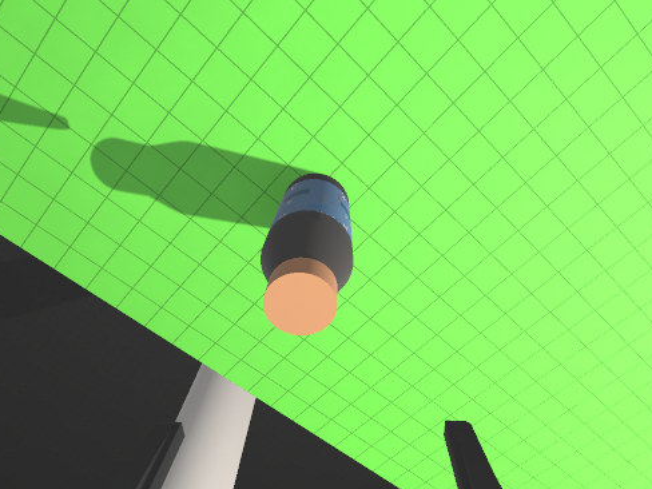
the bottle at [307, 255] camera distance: 16.9 cm.
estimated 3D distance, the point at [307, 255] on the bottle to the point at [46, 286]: 137.9 cm.
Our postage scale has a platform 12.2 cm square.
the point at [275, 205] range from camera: 27.2 cm.
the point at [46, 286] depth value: 125.3 cm.
